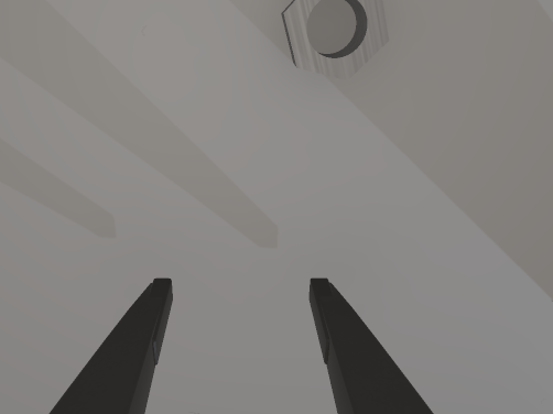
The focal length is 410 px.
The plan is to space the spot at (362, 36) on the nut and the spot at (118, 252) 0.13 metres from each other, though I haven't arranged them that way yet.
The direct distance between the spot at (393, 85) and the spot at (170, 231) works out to 0.092 metres.
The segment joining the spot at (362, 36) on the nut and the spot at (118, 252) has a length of 0.113 metres.
